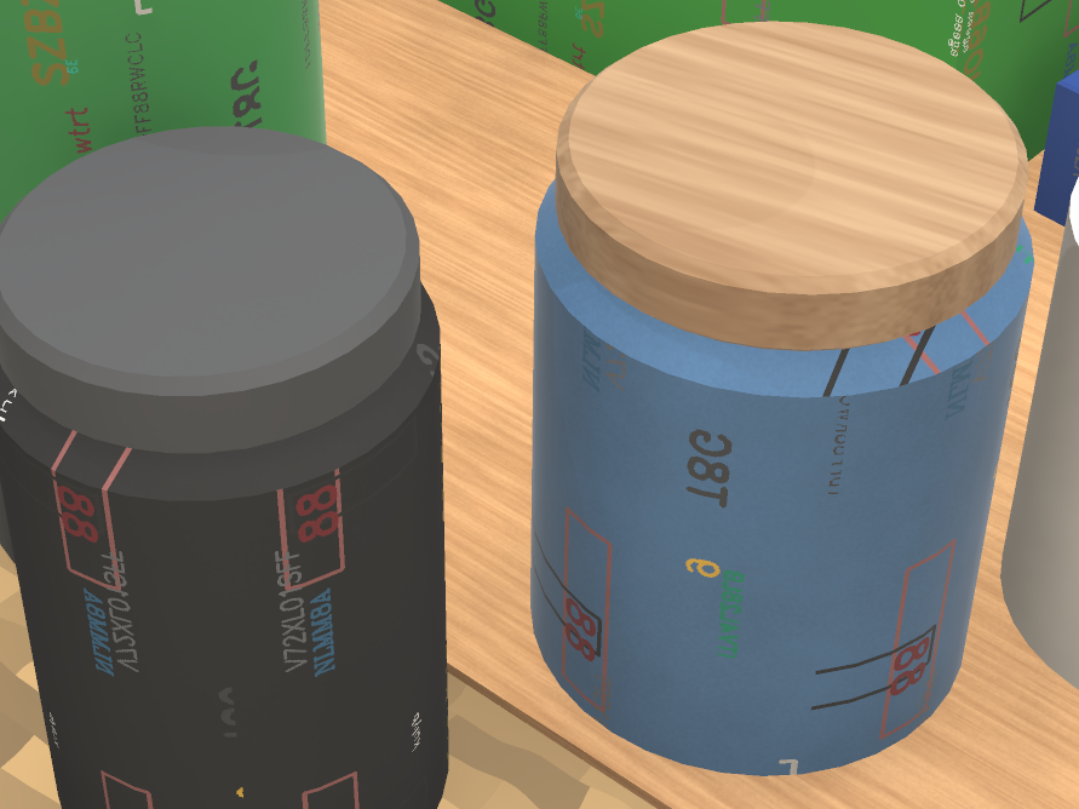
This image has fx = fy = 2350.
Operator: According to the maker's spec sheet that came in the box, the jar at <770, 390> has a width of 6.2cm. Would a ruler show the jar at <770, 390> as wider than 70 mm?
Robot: No
